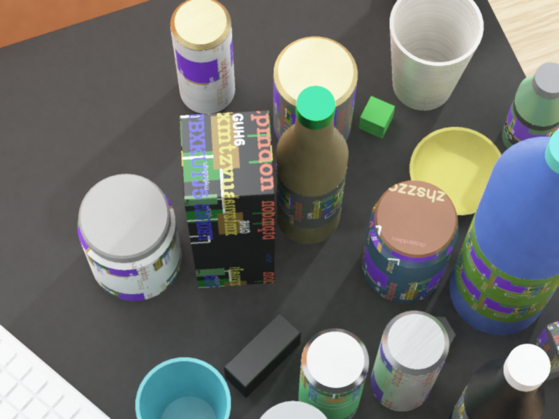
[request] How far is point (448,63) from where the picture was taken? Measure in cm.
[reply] About 113.2 cm.
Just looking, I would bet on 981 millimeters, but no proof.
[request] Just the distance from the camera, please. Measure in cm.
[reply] About 113.2 cm.
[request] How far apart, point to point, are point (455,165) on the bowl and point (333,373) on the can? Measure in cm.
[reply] About 29.6 cm.
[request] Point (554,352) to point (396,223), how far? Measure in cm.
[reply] About 17 cm.
